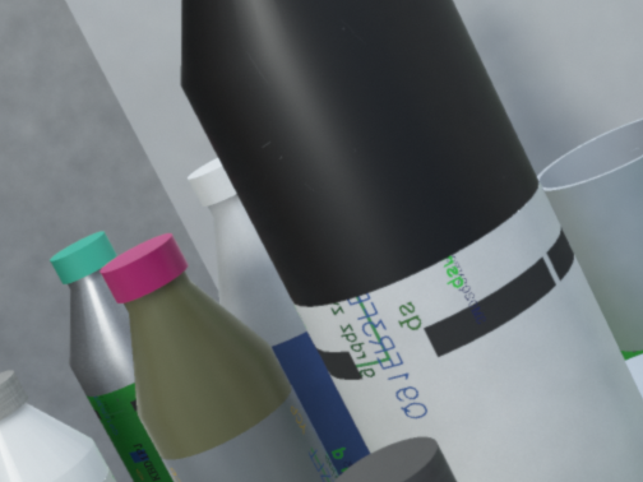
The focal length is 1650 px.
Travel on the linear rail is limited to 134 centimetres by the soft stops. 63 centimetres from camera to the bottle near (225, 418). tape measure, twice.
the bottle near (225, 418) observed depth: 63 centimetres
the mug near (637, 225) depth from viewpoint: 82 centimetres
